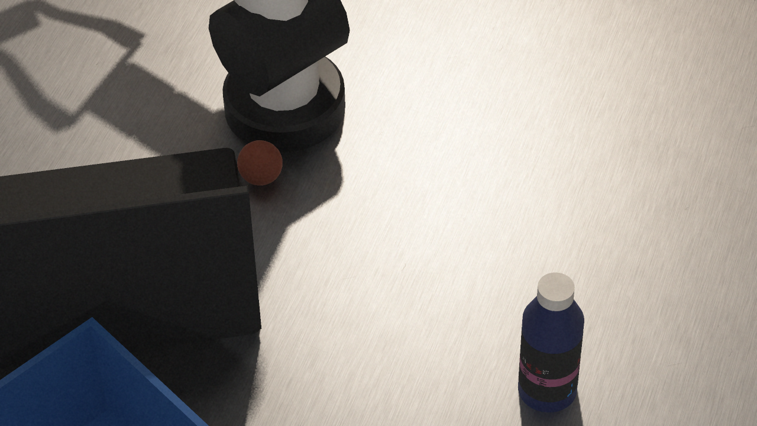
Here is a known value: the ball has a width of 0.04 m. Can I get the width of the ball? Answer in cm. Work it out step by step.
True size = 4.0 cm (your figure)
No estimate is needed, so the answer is 4.0 cm.
